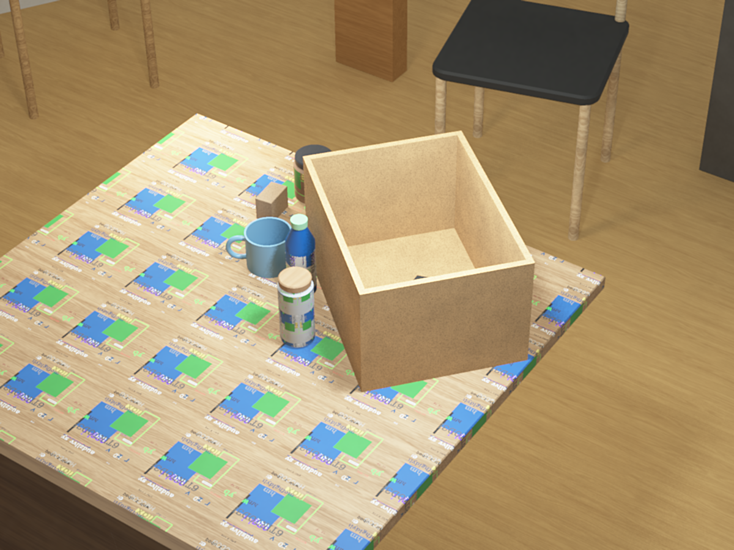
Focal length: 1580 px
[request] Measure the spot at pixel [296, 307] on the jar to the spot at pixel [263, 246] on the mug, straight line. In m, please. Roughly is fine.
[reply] Approximately 0.2 metres
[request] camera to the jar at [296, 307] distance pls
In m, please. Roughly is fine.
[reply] Approximately 2.7 metres
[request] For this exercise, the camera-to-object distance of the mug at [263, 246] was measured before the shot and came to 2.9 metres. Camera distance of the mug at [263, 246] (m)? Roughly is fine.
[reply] 2.9 metres
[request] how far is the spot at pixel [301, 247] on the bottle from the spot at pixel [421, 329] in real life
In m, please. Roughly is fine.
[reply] Approximately 0.3 metres
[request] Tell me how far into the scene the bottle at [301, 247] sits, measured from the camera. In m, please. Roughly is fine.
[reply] Approximately 2.8 metres
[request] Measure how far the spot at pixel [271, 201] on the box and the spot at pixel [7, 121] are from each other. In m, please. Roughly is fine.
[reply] Approximately 1.9 metres
